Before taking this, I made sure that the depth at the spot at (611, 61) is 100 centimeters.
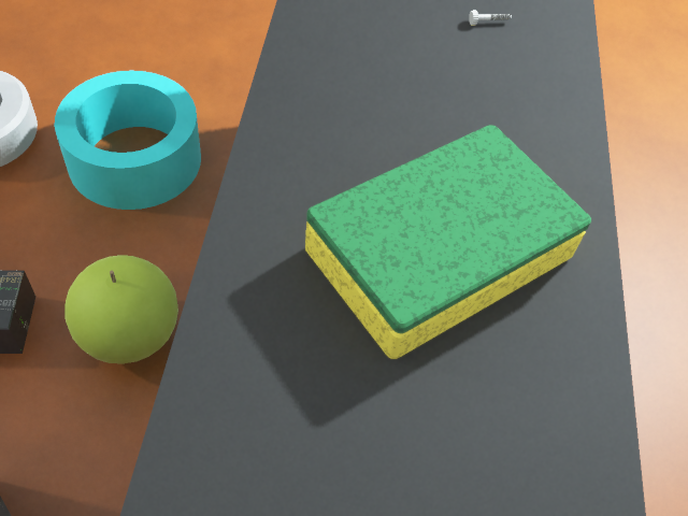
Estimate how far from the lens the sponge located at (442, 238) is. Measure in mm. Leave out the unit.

373

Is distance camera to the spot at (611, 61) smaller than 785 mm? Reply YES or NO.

NO

